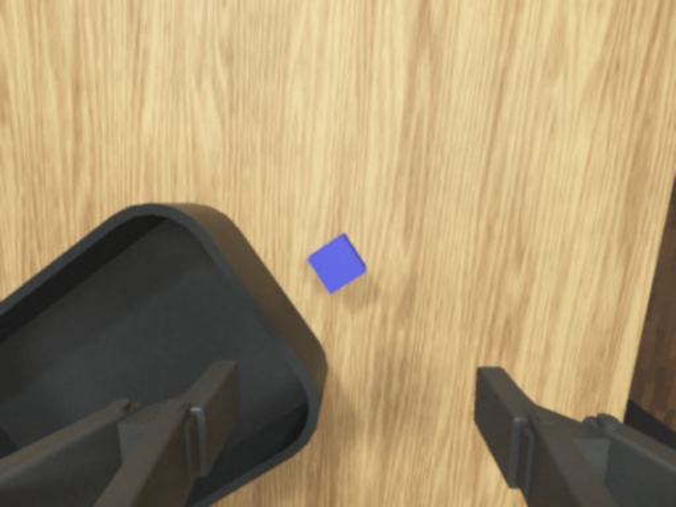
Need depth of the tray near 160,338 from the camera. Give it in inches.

Relative to the camera, the tray near 160,338 sits at a depth of 7.4 inches.

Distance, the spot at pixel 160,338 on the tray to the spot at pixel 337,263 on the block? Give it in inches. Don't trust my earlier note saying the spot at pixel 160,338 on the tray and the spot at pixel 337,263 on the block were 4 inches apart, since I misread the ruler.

The 3D distance between the spot at pixel 160,338 on the tray and the spot at pixel 337,263 on the block comes to 4.3 inches.

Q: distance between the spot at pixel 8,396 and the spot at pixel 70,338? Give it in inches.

Measured in 3D, the distance from the spot at pixel 8,396 to the spot at pixel 70,338 is 2.2 inches.

